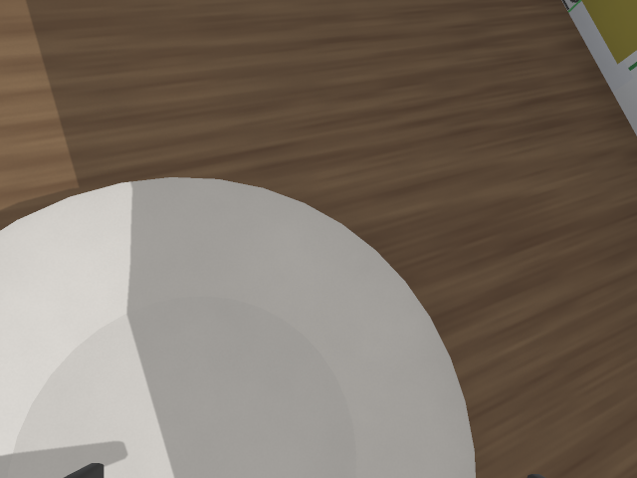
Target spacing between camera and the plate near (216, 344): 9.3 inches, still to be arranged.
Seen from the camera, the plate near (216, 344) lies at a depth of 7.9 inches.
